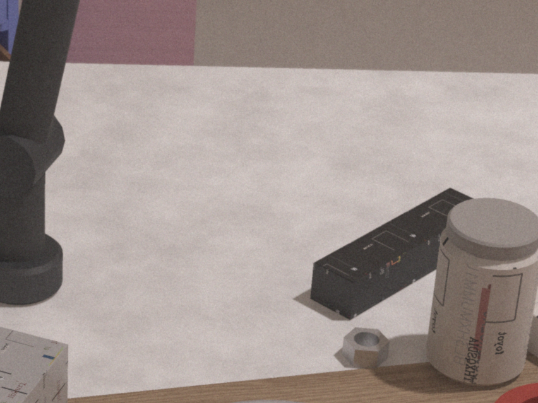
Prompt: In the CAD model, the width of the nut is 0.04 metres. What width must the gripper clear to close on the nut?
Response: For the nut, the width is 0.04 metres.

